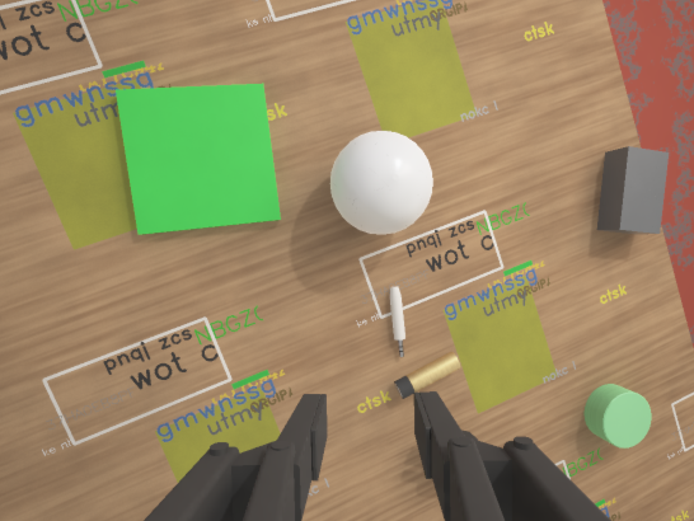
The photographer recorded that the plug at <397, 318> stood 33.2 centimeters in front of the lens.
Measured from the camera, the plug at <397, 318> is 33.2 centimeters away.
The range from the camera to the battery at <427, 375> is 33.3 centimeters.
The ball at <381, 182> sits 26.6 centimeters from the camera.
